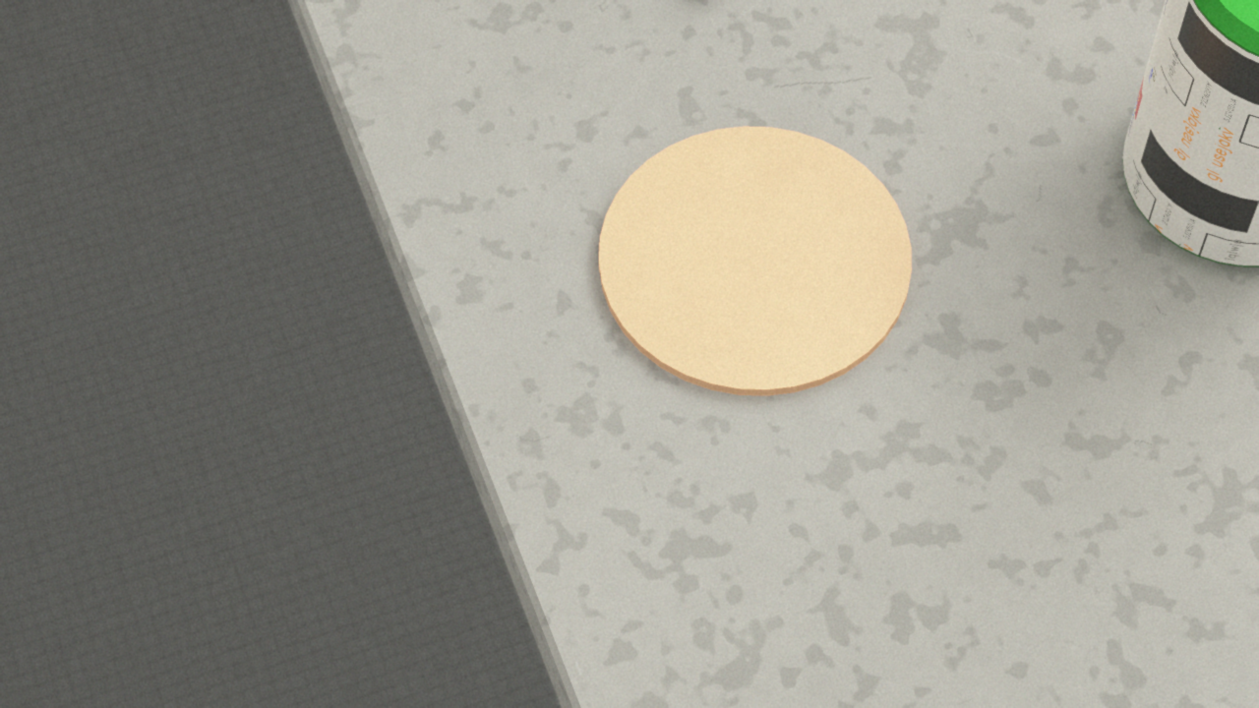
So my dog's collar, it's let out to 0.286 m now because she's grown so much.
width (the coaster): 0.098 m
